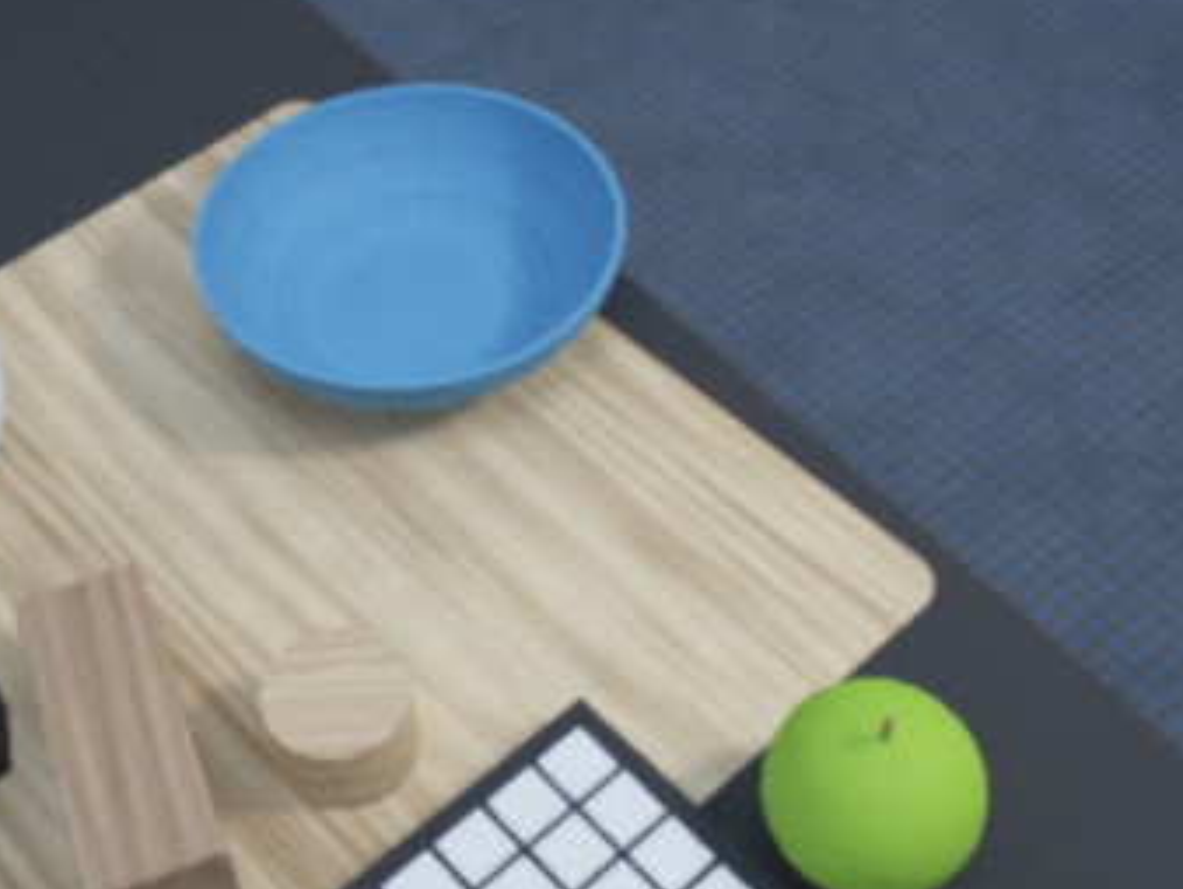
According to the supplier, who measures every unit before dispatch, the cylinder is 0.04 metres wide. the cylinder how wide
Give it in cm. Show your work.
Physical span ≈ 4.0 cm (your figure)
Answer: 4.0 cm
